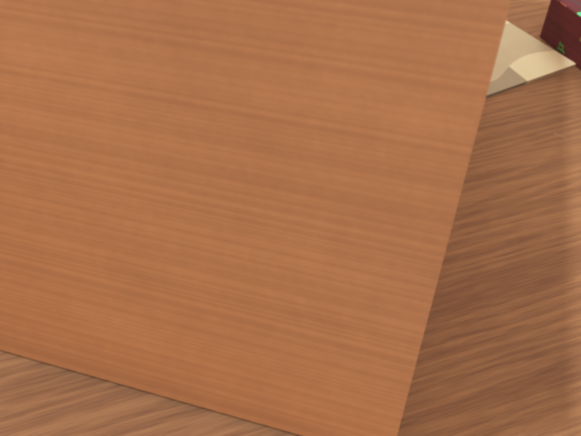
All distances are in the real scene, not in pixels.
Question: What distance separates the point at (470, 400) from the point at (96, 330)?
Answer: around 0.177 m

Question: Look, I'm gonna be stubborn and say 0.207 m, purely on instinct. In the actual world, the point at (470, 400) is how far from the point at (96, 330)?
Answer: around 0.177 m

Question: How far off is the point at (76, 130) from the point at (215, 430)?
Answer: around 0.163 m

